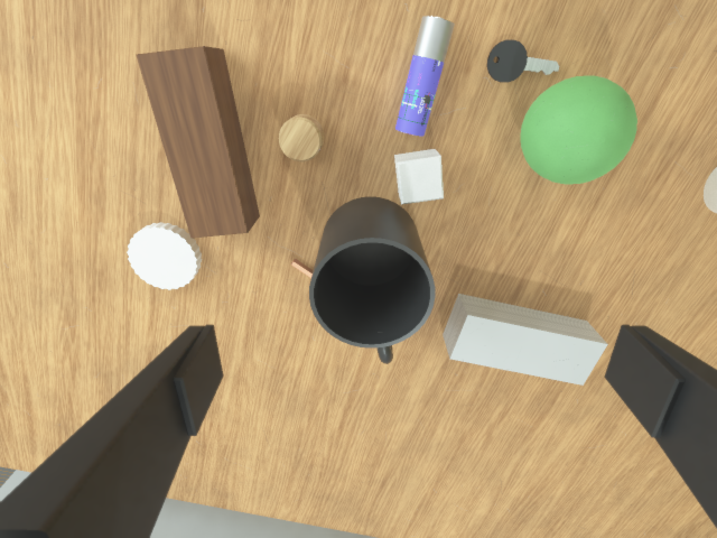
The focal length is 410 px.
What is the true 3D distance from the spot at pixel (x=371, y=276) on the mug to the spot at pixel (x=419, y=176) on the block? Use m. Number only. 0.1
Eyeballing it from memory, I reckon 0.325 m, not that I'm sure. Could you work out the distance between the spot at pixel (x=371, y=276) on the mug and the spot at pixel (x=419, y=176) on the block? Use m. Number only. 0.1
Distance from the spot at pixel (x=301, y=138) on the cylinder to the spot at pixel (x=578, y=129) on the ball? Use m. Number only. 0.172
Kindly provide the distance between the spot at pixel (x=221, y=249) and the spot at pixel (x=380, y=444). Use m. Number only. 0.265
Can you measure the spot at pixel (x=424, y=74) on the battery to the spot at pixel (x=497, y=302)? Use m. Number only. 0.199
